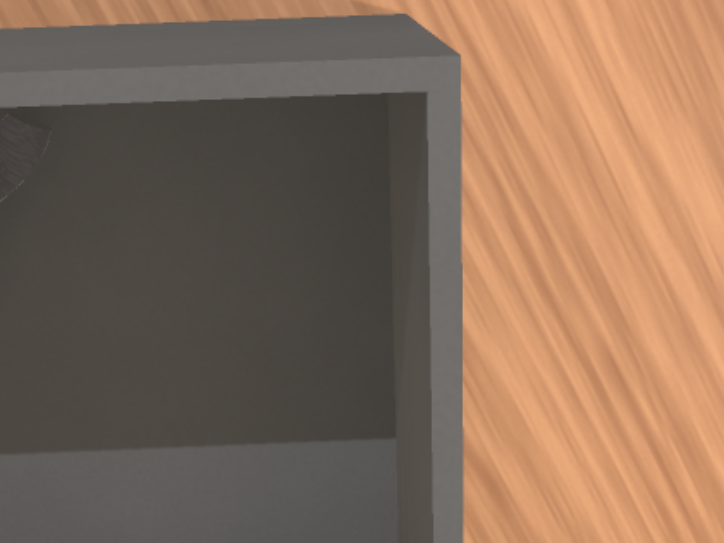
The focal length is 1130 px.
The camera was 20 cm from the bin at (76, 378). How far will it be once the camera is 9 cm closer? 11 cm
